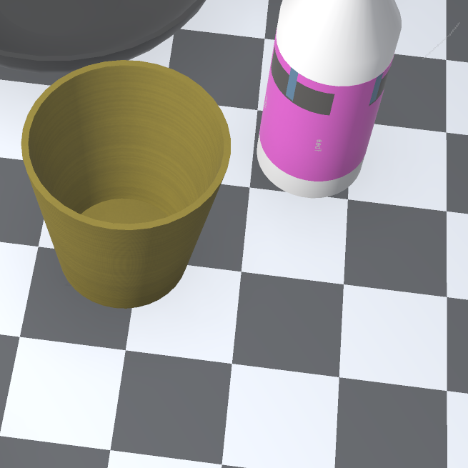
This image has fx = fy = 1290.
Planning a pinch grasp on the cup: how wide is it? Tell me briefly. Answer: Approximately 8.5 cm.
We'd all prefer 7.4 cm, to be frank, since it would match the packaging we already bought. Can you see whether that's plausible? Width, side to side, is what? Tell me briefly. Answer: Somewhere near 8.5 cm.
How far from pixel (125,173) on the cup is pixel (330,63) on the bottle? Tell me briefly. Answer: I get 12.1 cm.
